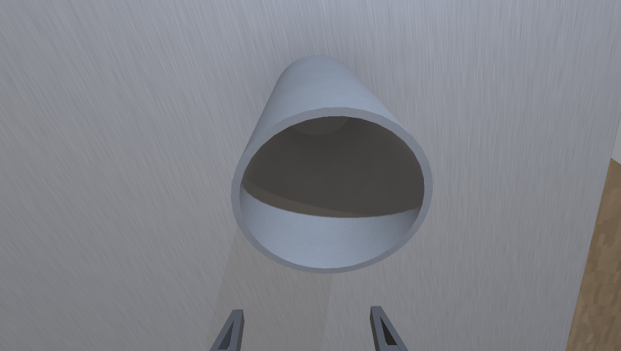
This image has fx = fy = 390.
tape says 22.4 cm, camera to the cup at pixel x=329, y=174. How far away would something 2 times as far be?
44.8 cm.
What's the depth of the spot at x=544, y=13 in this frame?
22.7 cm.
